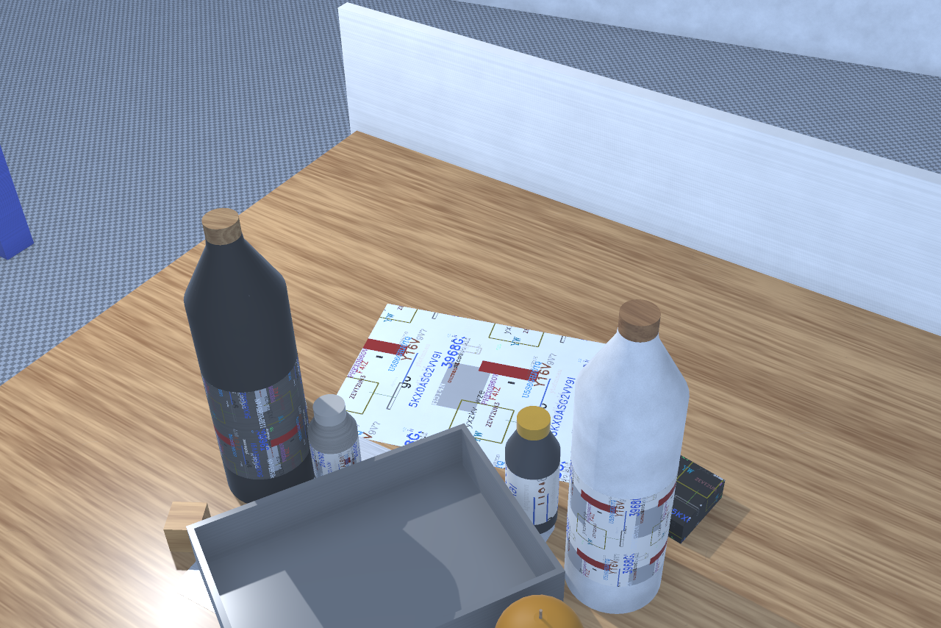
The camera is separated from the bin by 103 centimetres.
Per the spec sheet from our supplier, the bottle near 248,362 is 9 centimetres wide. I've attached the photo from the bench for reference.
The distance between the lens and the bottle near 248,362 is 100 centimetres.
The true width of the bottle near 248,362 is 9 centimetres.
